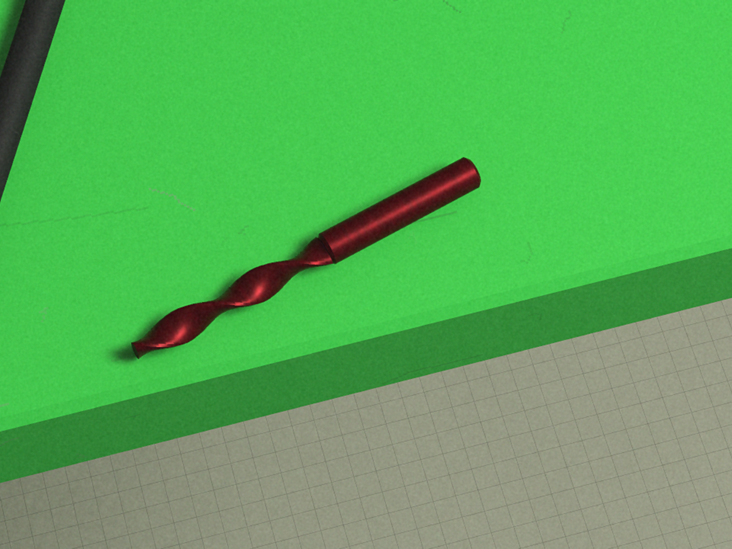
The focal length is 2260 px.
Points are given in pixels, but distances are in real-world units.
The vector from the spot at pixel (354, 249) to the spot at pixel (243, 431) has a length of 84.5 cm.
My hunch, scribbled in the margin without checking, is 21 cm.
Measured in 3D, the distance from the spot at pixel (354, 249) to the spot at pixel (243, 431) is 84.5 cm.
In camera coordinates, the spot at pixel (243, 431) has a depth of 128.8 cm.
